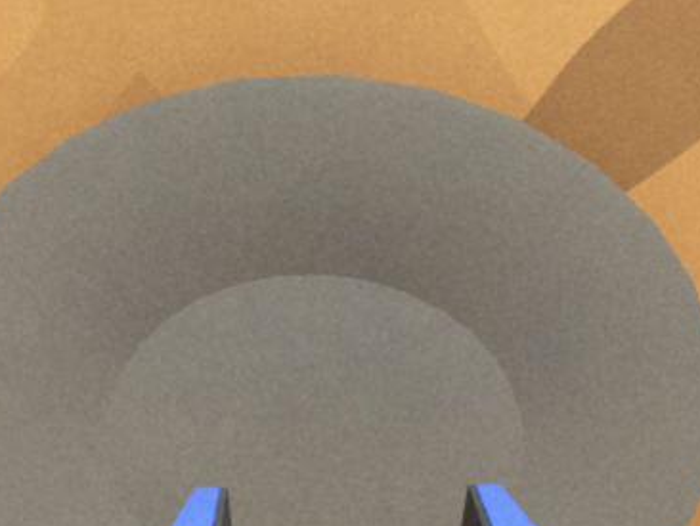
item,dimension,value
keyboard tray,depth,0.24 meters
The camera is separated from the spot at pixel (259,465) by 0.17 meters.
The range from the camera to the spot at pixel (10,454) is 0.15 meters.
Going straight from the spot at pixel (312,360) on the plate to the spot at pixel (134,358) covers 0.05 meters.
